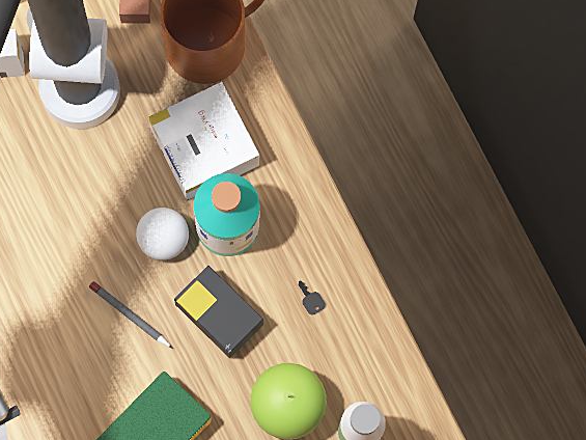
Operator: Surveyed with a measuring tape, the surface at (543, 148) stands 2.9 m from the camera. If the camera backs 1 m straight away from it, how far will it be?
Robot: That comes to 3.9 m.
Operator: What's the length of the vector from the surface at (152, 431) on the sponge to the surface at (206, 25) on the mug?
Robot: Straight line: 0.46 m.
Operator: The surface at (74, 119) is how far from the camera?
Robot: 2.34 m from the camera.
